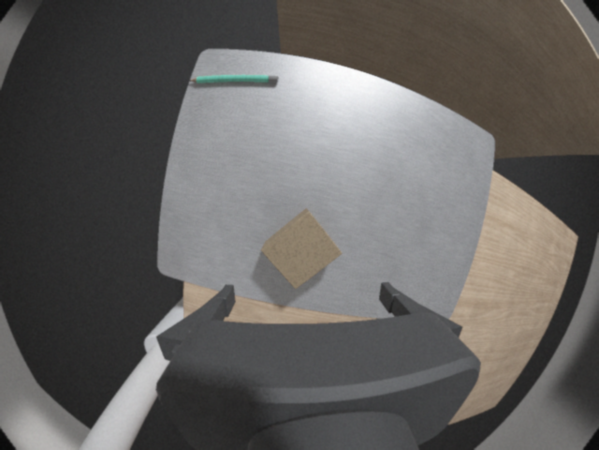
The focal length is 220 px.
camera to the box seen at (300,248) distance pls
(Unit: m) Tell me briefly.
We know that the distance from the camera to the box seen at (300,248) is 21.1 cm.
0.211 m.

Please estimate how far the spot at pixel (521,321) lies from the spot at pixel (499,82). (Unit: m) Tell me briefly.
0.546 m

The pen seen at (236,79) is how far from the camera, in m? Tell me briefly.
0.209 m.

